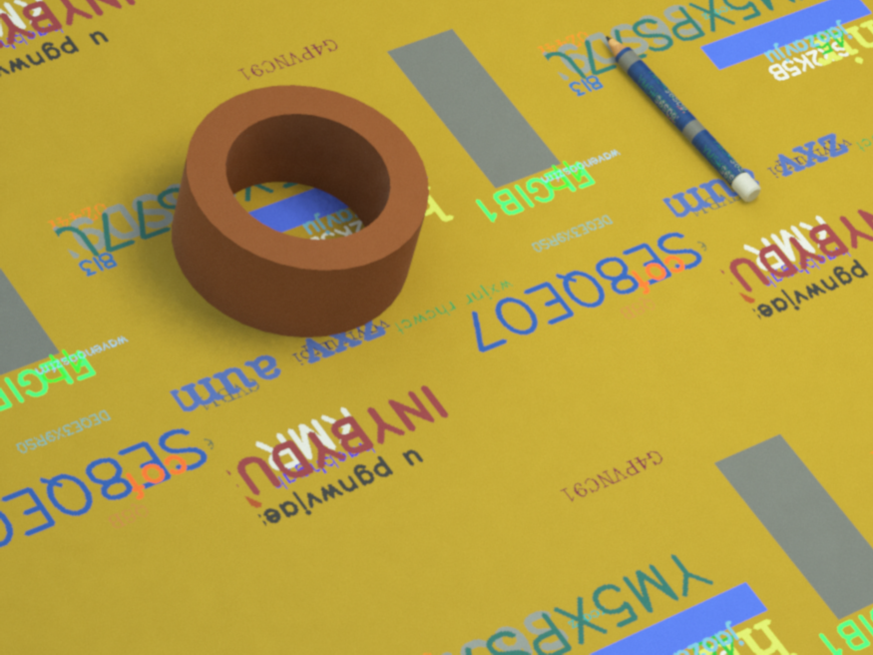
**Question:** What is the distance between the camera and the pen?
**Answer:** 1.89 m.

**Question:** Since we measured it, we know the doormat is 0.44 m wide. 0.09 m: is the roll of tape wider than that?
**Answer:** Yes.

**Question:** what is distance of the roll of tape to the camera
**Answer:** 1.72 m.

